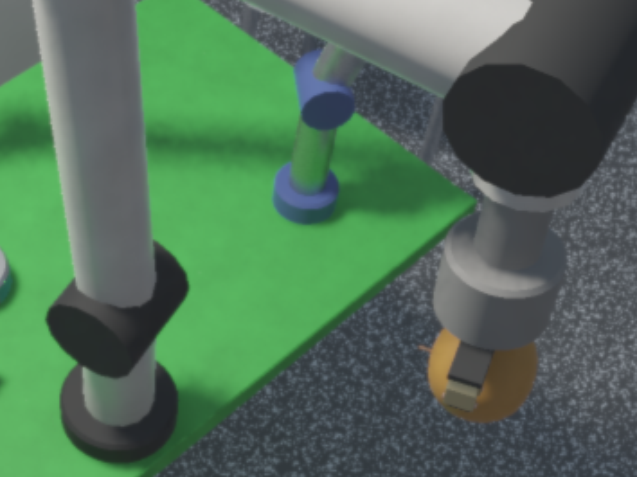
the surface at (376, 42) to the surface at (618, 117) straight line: 5.4 inches
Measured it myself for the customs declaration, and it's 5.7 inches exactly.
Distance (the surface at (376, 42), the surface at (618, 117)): 5.7 inches
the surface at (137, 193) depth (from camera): 40.4 inches
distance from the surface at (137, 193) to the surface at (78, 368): 13.7 inches
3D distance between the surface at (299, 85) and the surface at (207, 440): 43.8 inches
